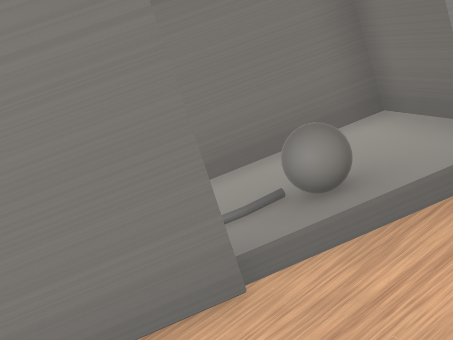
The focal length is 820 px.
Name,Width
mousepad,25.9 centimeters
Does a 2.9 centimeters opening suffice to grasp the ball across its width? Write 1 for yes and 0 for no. 0
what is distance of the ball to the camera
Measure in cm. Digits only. 47.3
